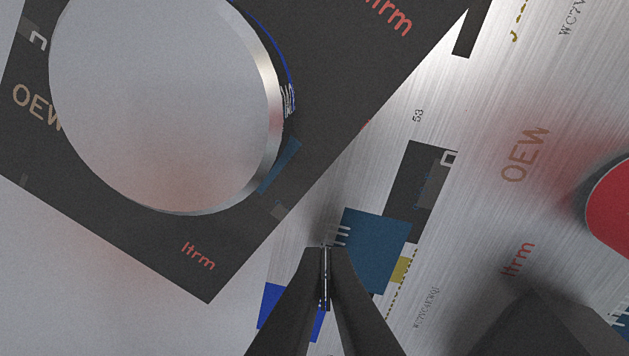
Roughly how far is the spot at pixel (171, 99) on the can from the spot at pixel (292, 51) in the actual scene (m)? The distance is about 0.053 m.
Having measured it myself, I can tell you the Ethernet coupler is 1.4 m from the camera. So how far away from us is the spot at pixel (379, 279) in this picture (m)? The spot at pixel (379, 279) sits about 0.169 m away.
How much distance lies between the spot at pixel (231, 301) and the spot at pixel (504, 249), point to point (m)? About 0.168 m.
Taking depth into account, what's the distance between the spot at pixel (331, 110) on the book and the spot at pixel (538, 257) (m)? That's roughly 0.14 m.
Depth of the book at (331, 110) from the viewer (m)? Somewhere near 0.126 m.
